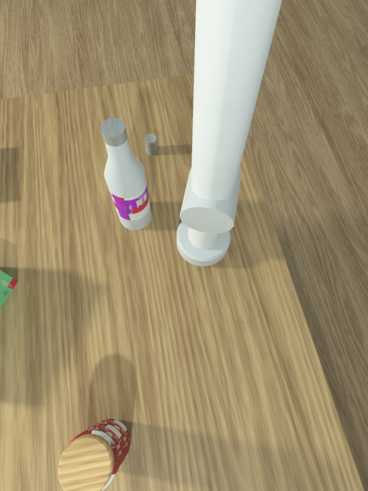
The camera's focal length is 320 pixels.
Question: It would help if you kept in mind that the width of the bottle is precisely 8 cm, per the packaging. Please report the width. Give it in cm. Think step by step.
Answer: True size = 8.0 cm (given)
No estimate is needed, so the answer is 8.0 cm.
